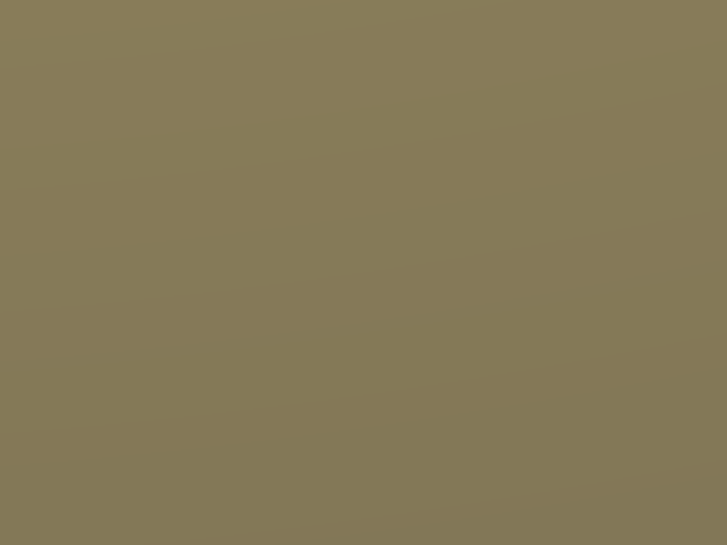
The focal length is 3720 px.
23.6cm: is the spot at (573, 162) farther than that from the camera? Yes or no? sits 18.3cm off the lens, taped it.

No.

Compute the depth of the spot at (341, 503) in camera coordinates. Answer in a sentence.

It's 20.7cm away.

